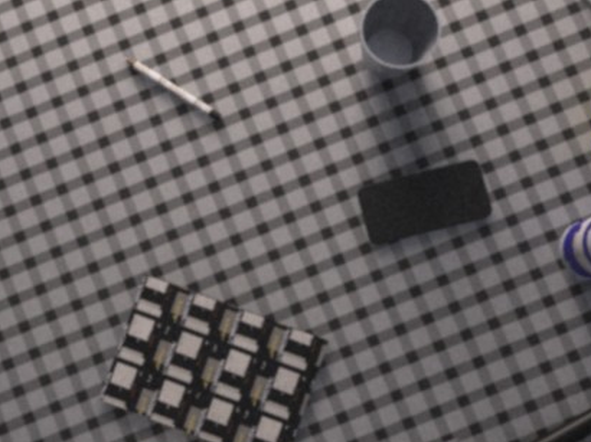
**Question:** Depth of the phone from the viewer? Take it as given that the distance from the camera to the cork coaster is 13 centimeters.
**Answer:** roughly 130 centimeters

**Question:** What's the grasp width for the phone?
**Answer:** roughly 7 centimeters

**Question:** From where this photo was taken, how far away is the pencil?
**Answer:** roughly 134 centimeters

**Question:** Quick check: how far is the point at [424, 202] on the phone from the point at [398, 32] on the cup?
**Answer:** roughly 20 centimeters

